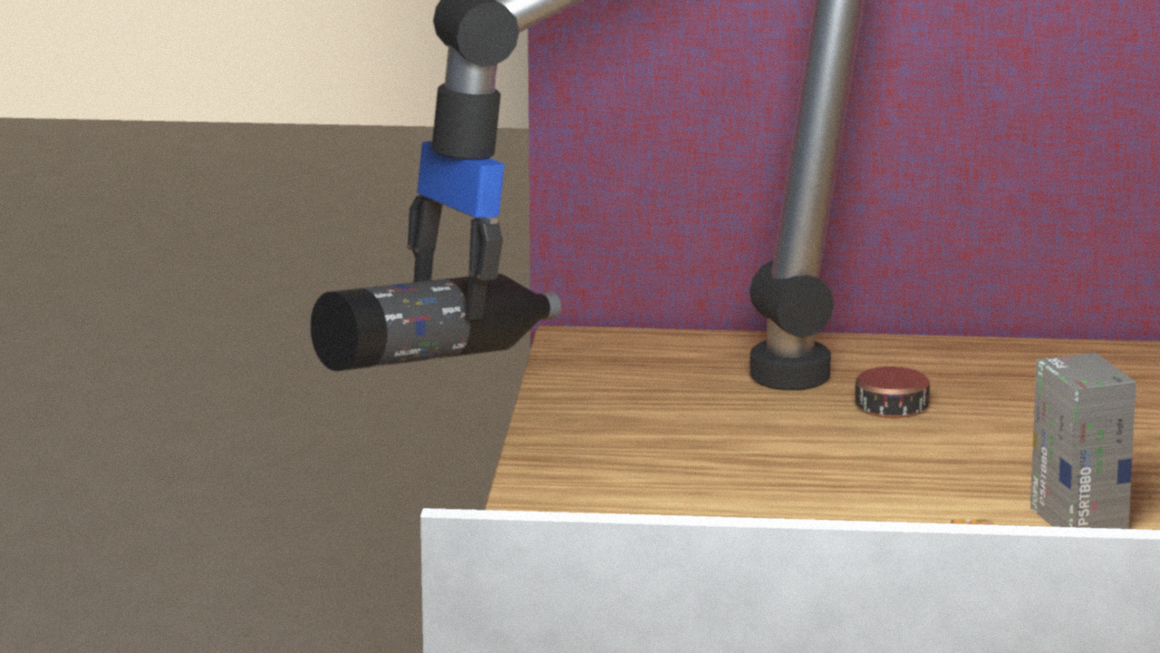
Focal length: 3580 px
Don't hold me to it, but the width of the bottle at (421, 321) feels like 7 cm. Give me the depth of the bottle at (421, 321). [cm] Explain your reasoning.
True size ≈ 8.5 cm
Edge pixels: (431, 280), (440, 357)
Size in pixels = √((440 - 431)² + (357 - 280)²) = 78 px
Depth = focal length · true size / size in pixels = 3580 · 8.5 / 78 = 390.1 cm
